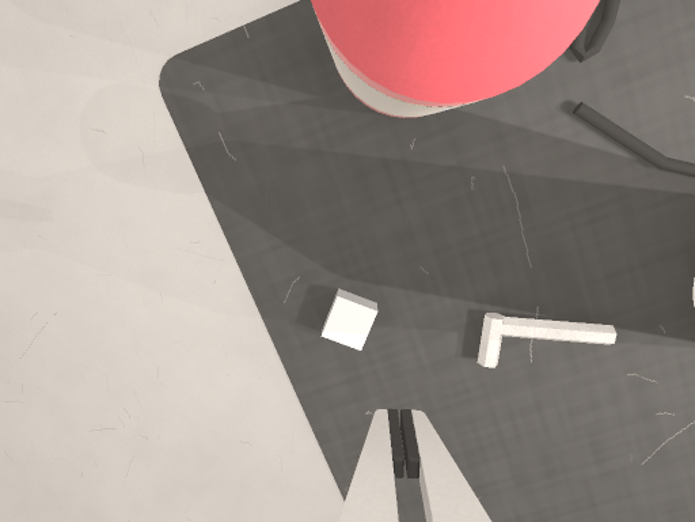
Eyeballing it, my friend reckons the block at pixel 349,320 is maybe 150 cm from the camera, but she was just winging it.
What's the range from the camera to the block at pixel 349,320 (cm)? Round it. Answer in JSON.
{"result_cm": 21}
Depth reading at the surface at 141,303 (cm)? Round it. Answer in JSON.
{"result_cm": 23}
